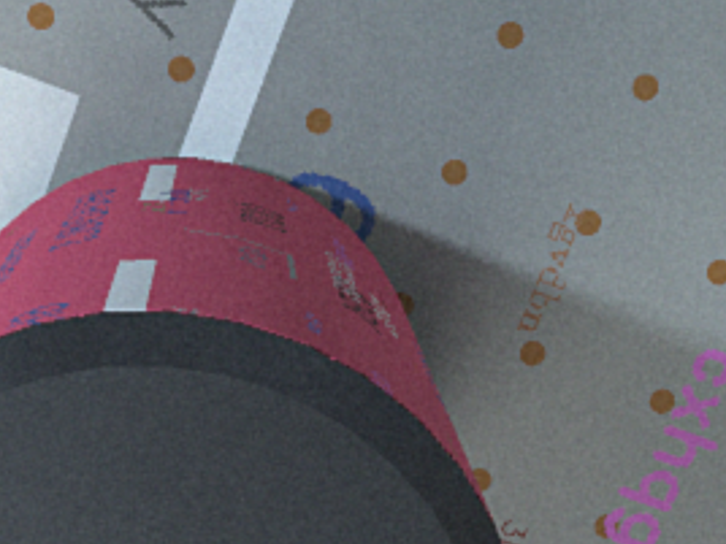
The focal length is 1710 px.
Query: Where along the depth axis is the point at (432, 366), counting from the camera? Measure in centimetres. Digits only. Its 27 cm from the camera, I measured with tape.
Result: 27
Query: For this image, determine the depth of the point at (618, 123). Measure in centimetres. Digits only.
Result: 26.4
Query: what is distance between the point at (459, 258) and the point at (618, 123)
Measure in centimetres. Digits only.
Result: 3.2
